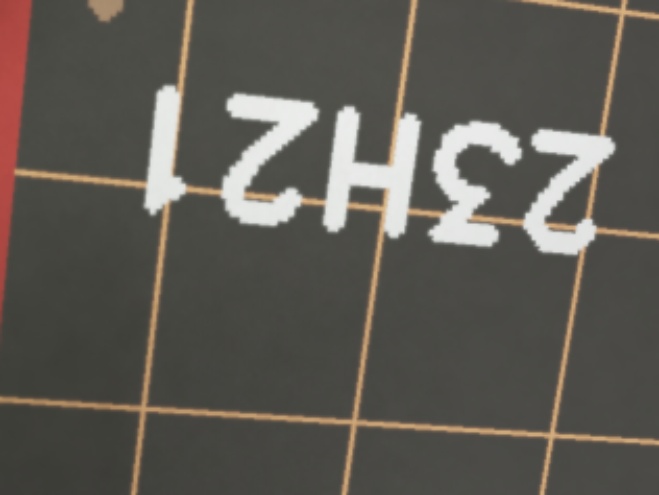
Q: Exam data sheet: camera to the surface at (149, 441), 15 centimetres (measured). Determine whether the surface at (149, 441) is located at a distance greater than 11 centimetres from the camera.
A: Yes
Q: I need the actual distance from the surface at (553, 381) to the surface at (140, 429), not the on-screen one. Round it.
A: 7 centimetres
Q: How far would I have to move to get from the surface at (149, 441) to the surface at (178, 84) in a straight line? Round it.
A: 5 centimetres
